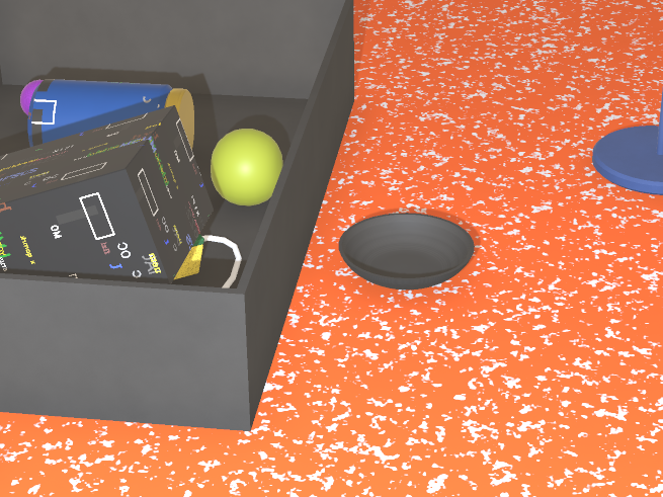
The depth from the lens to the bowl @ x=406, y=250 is 138.3 centimeters.
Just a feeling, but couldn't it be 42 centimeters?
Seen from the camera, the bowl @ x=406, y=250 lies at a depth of 138.3 centimeters.
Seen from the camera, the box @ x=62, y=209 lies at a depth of 114.7 centimeters.
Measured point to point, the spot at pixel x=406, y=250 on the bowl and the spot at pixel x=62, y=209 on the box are 35.7 centimeters apart.
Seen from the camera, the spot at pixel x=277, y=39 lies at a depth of 164.3 centimeters.
